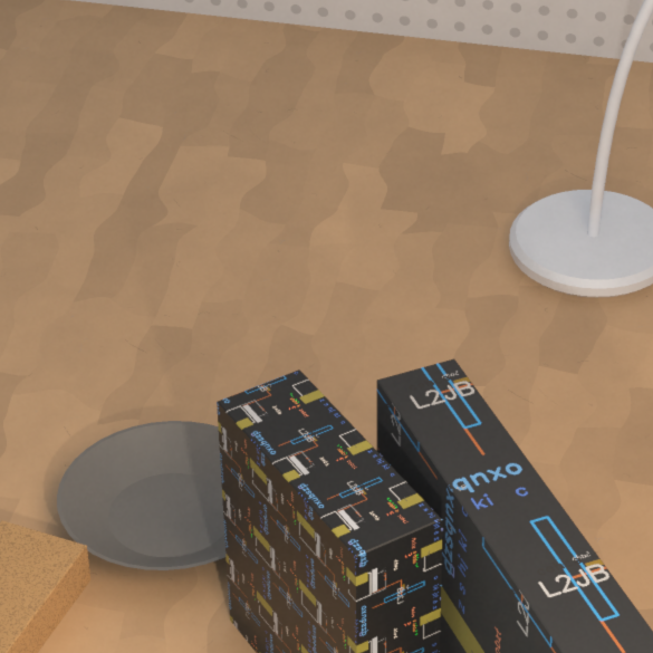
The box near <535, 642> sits 131cm from the camera.
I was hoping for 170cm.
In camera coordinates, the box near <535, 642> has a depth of 131cm.
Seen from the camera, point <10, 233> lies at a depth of 193cm.
